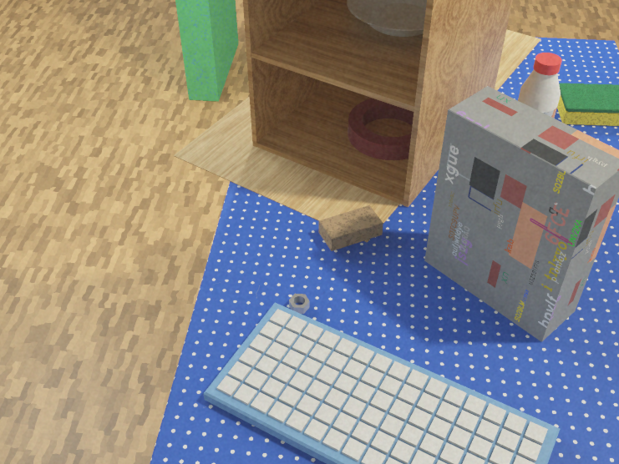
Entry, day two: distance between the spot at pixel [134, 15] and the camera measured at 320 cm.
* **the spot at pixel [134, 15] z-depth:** 320 cm.
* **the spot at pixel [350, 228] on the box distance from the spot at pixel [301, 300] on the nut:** 11 cm.
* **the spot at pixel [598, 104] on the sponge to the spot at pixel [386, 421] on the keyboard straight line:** 58.3 cm.
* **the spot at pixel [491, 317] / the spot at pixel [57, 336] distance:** 144.6 cm.
